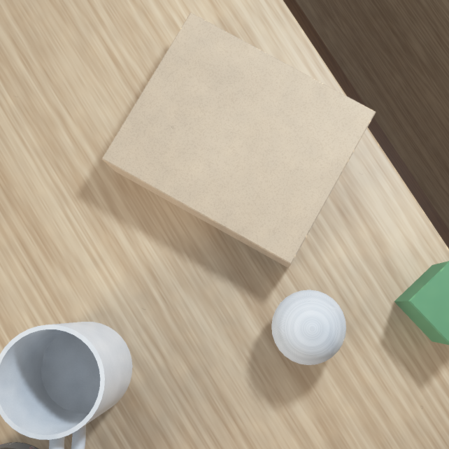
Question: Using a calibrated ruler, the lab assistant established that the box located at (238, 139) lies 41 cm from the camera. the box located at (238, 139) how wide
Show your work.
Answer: Distance from the camera = 41.0 cm (given)
Edges: (145, 86), (332, 189)
Apparent span = sqrt((332 - 145)^2 + (189 - 86)^2) = 213 px
Focal length: about 540 px
Real span = distance from the camera * apparent span / focal length = 41.0 * 213 / 540 = 16.2 cm
